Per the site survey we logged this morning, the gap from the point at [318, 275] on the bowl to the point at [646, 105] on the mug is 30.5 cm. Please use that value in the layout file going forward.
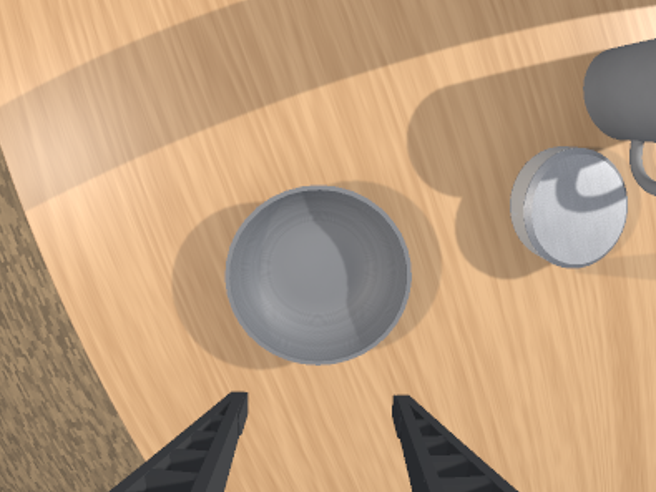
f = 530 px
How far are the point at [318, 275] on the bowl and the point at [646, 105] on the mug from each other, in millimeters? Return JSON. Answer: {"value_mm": 305}
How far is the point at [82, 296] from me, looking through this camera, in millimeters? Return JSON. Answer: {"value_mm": 458}
